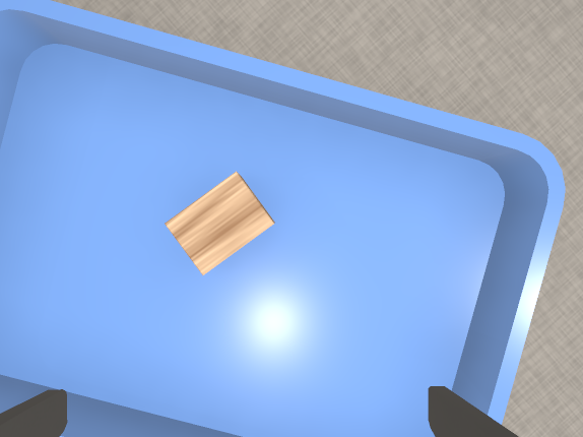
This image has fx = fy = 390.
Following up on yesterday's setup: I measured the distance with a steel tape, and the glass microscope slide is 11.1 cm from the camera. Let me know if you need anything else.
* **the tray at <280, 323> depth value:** 19.6 cm
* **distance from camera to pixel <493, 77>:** 20.1 cm
